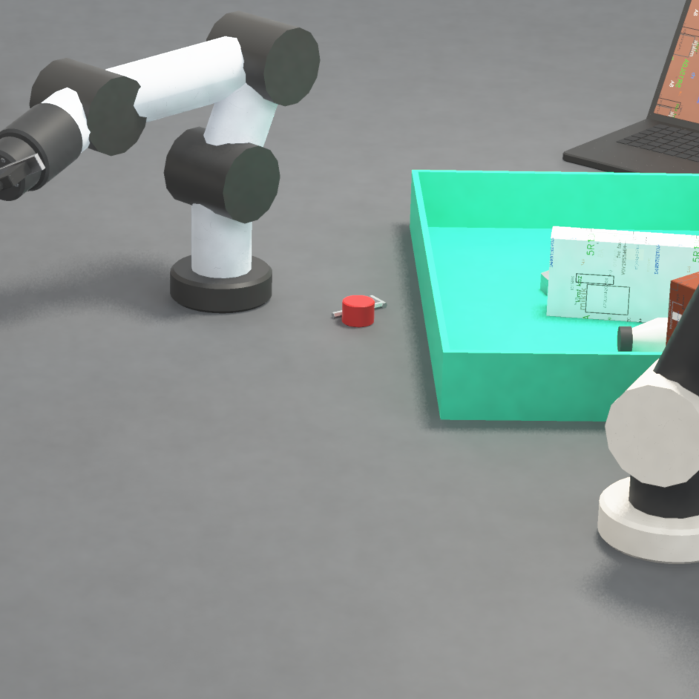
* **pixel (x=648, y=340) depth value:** 2.8 m.
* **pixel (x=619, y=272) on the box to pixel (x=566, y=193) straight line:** 0.32 m.
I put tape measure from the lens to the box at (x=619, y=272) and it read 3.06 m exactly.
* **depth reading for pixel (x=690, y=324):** 2.43 m.
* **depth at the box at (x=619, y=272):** 3.06 m.
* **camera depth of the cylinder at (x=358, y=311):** 3.04 m.
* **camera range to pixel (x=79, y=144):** 2.93 m.
